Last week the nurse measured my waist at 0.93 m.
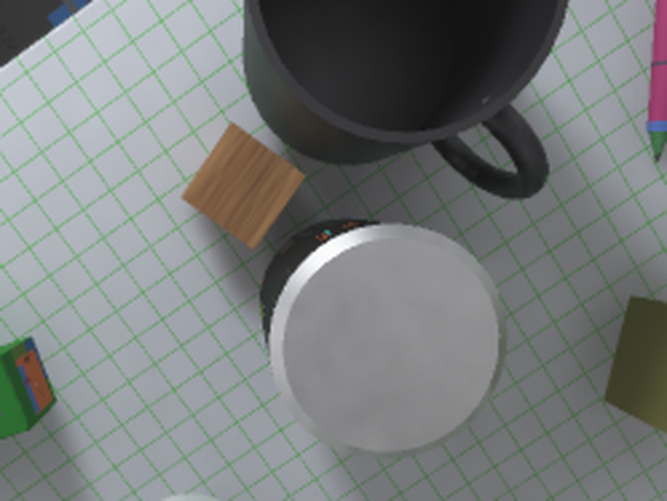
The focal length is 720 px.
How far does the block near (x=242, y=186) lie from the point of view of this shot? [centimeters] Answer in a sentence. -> I'd estimate 28.4 centimetres.
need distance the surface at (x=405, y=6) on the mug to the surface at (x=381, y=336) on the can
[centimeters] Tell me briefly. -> Approximately 16.3 centimetres.
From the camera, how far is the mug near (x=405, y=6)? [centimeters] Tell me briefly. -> Estimated at 32 centimetres.
